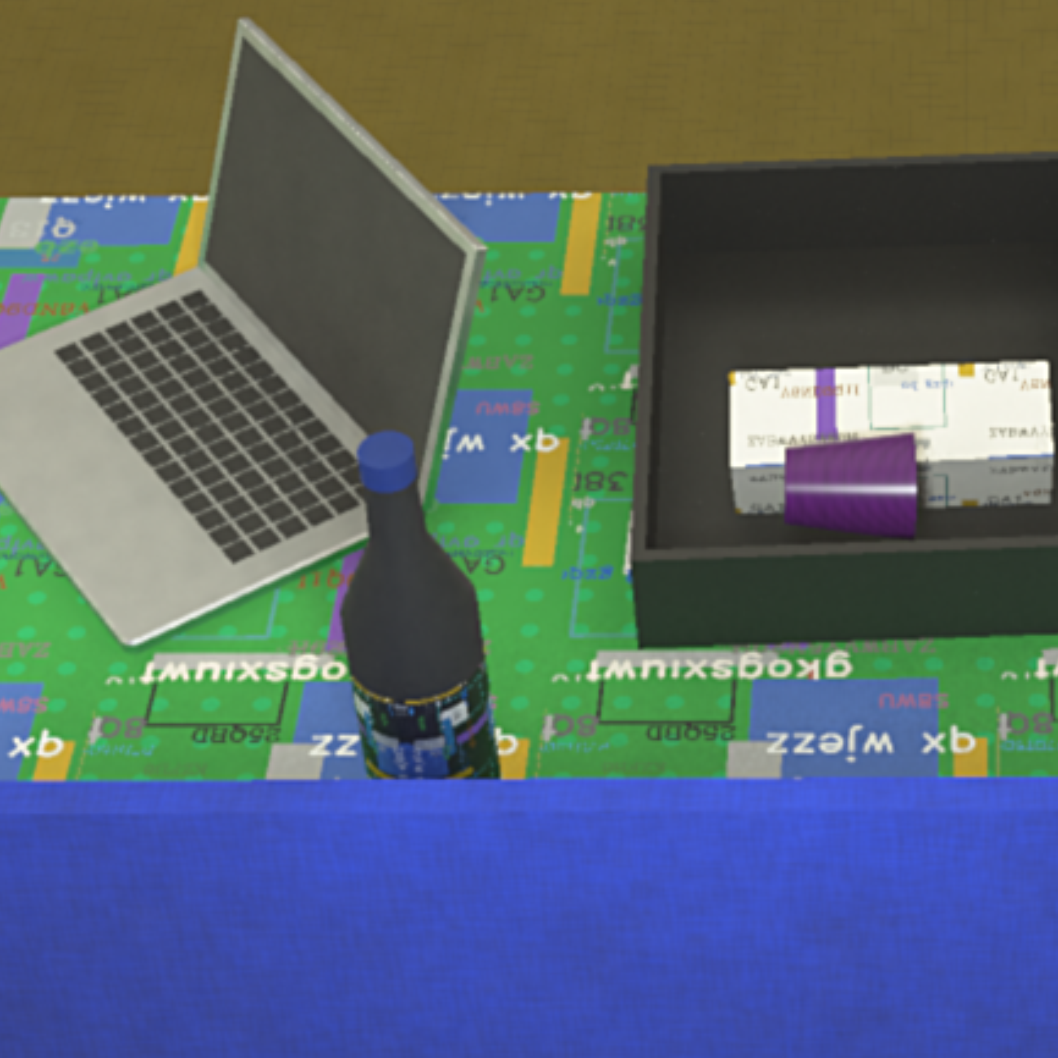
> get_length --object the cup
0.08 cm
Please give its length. About 0.08 meters, going by the photo. Is 0.08 cm a typo?
